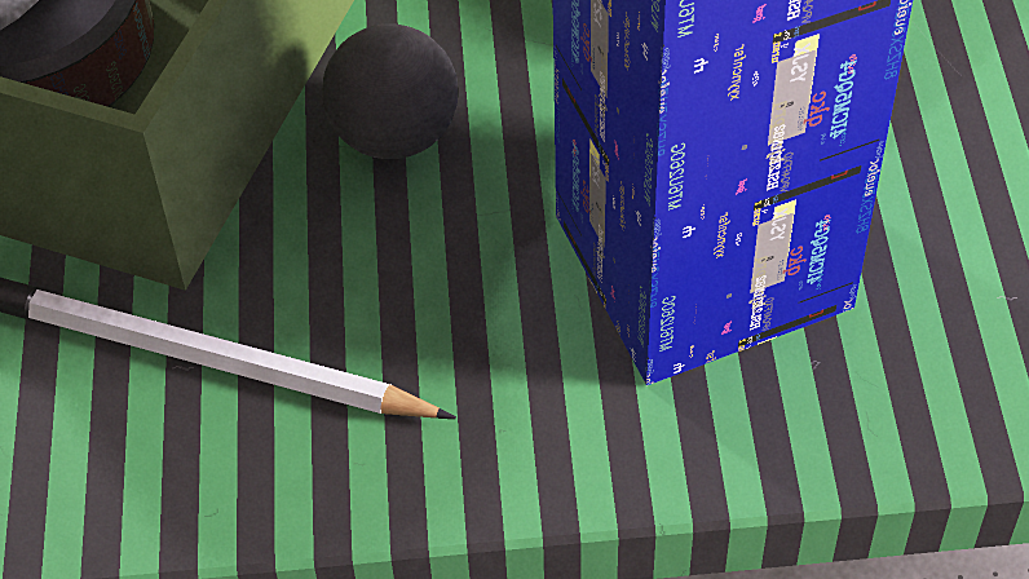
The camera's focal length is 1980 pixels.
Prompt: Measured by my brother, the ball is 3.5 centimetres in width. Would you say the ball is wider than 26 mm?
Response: yes

